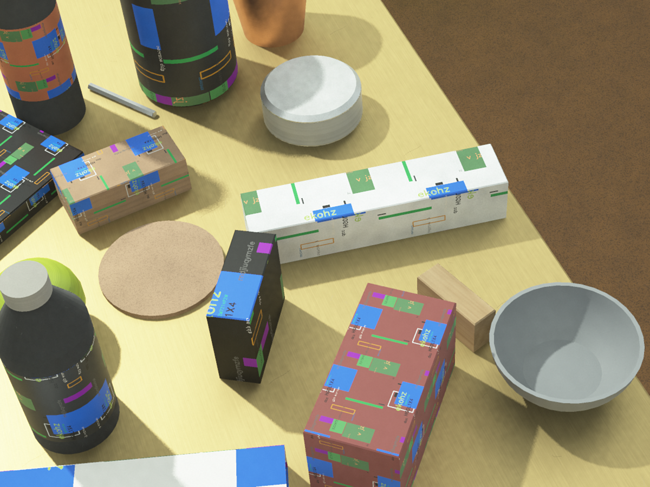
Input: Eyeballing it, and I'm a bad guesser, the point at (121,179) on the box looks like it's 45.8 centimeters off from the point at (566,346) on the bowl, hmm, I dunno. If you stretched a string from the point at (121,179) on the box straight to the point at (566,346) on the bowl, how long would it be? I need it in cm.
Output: Approx. 36.5 centimeters.
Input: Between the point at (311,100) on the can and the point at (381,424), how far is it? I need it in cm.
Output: Approx. 34.9 centimeters.
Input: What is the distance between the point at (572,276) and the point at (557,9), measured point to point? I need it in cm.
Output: Approx. 73.1 centimeters.
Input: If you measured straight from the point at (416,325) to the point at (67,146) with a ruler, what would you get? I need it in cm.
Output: Approx. 37.3 centimeters.
